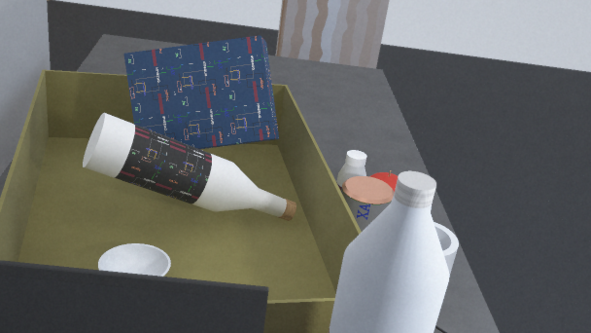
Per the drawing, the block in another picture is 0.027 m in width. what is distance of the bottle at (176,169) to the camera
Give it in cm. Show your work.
True size ≈ 7.3 cm
Endpoints: (183, 200), (201, 150)
Size in pixels = √((201 − 183)² + (200 − 150)²) = 53 px
Focal length ≈ 670 px
Distance from the camera = focal length × true size / size in pixels = 670 × 7.3 / 53 = 92.3 cm
